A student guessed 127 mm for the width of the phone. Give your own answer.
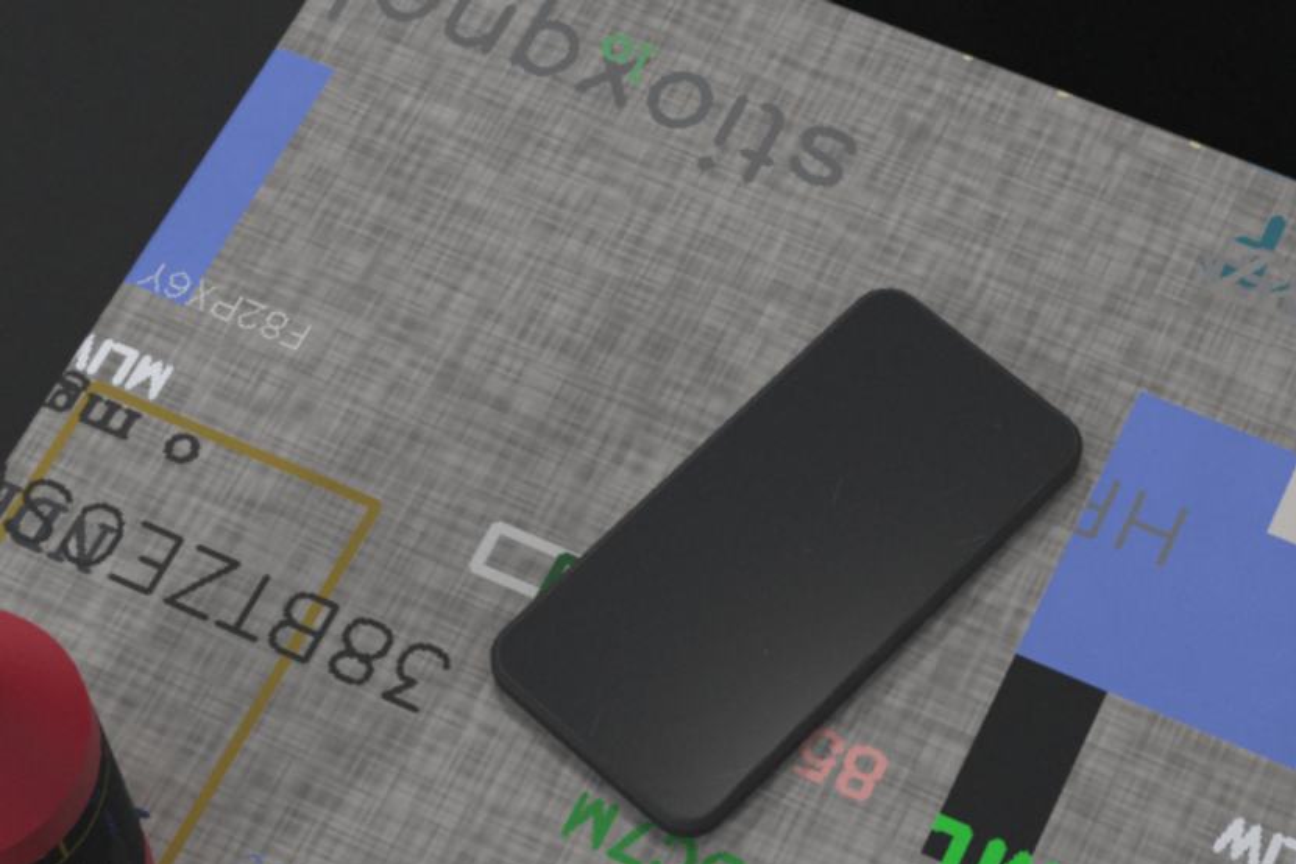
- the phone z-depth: 764 mm
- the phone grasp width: 68 mm
